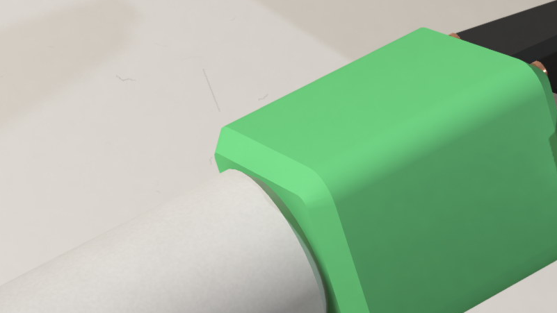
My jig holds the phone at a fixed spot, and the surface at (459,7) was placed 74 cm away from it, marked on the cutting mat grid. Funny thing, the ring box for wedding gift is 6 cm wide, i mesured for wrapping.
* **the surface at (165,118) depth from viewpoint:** 71 cm
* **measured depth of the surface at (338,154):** 42 cm
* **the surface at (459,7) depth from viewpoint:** 74 cm
